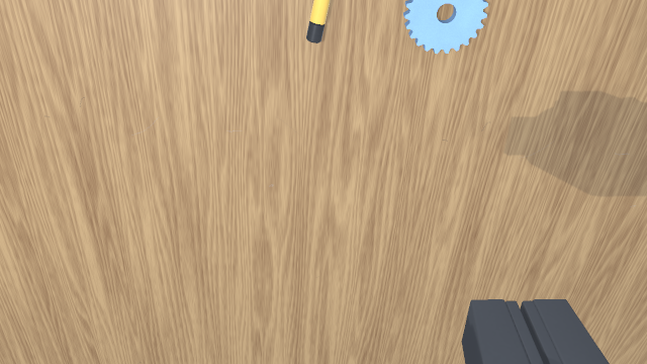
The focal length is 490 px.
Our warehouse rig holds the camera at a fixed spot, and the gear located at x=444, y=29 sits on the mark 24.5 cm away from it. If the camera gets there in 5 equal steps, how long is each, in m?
0.049 meters
